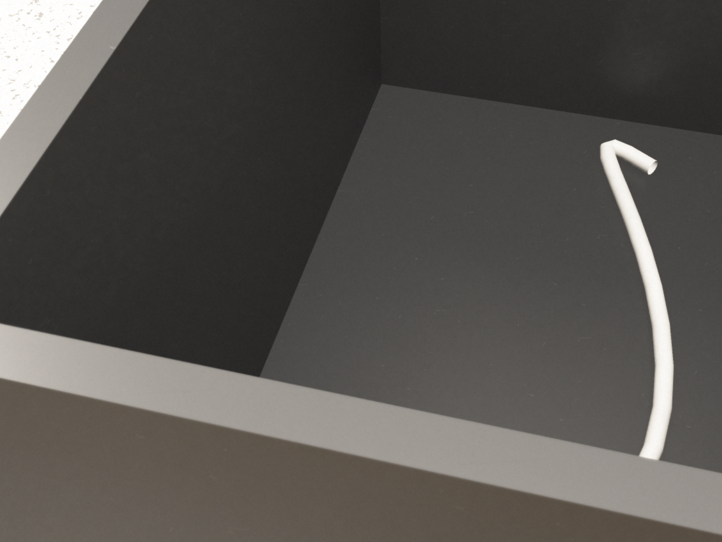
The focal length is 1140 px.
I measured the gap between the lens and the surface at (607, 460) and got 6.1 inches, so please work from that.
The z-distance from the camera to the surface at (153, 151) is 9.8 inches.
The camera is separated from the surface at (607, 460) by 6.1 inches.
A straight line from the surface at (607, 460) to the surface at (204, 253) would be 6.3 inches long.
